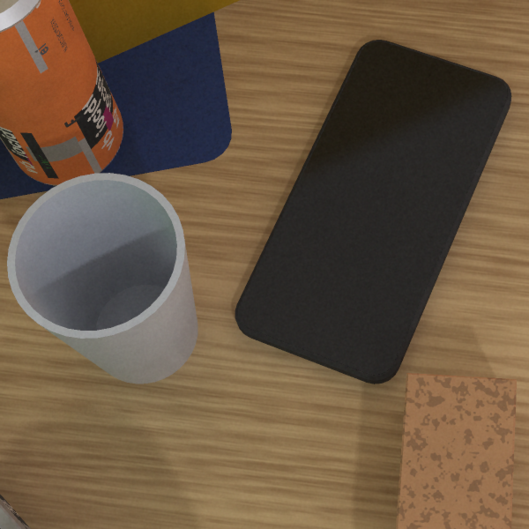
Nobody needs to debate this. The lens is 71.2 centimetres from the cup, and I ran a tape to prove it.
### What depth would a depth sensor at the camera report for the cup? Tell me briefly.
71.2 centimetres.

